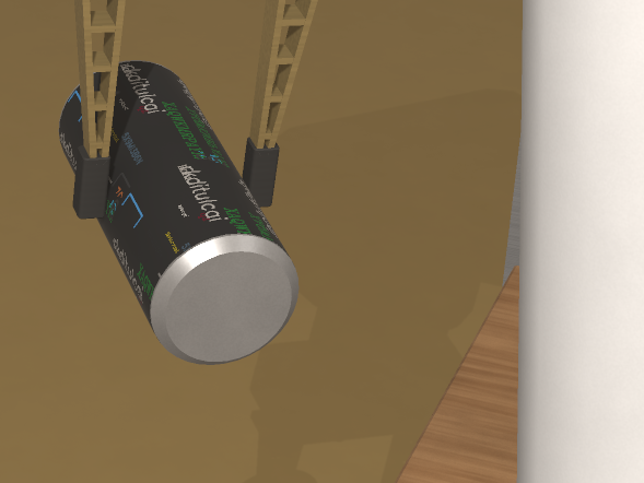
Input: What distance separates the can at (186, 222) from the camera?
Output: About 81.4 centimeters
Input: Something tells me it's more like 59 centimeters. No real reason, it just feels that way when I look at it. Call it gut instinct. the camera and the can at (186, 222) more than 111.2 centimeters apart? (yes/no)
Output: No
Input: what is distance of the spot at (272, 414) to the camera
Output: About 254.1 centimeters
